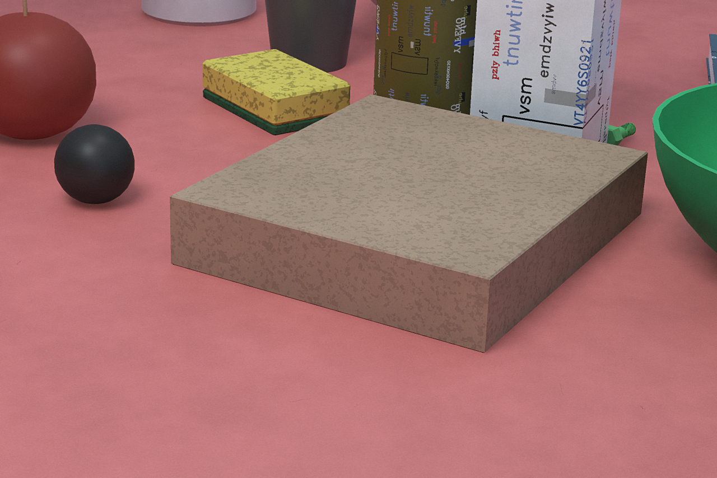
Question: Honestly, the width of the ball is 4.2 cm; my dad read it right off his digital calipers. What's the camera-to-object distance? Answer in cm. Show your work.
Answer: Actual size = 4.2 cm (your figure)
Opposite edges: (66, 136), (122, 192)
Apparent size = sqrt((122 - 66)^2 + (192 - 136)^2) = 79 px
Focal length: about 1530 px
Distance = focal length * actual size / apparent size = 1530 * 4.2 / 79 = 81.3 cm
